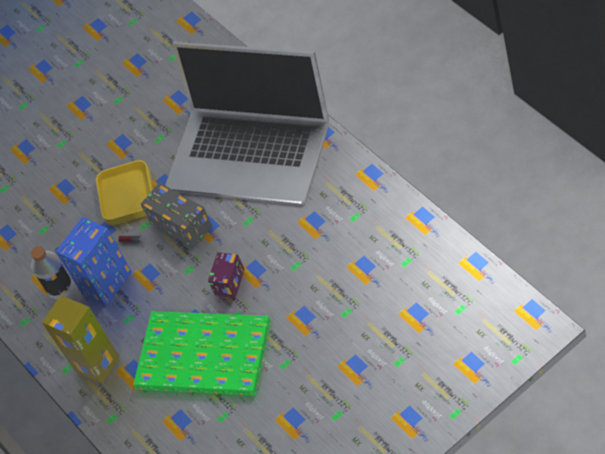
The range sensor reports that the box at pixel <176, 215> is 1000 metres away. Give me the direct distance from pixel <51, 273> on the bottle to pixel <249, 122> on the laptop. 0.58 metres
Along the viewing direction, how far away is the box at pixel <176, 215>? 1000 metres can't be right. It looks like about 3.67 metres.
